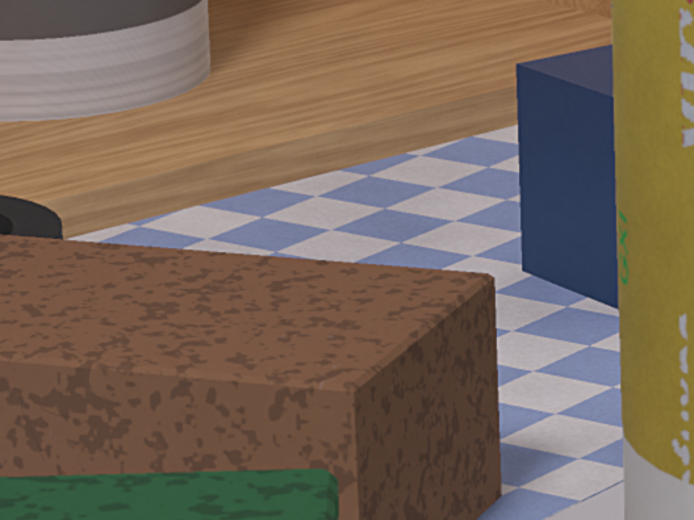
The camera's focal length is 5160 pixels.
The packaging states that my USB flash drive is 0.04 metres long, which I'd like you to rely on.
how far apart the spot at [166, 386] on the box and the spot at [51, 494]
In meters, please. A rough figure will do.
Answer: 0.07 metres
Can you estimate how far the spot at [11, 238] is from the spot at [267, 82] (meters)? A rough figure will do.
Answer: 0.19 metres
